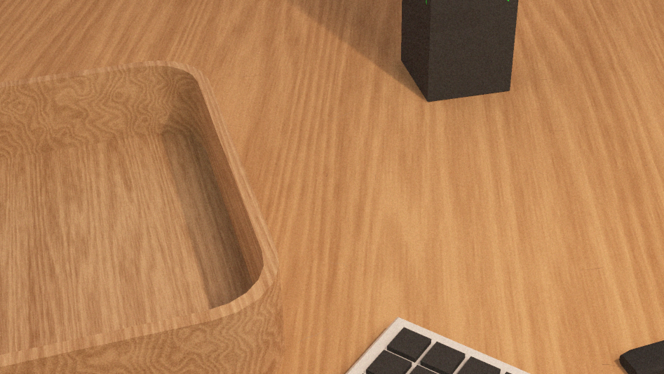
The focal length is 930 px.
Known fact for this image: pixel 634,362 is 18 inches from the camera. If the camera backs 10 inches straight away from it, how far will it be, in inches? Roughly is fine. 28 inches
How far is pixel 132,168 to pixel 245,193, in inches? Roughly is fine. 6 inches
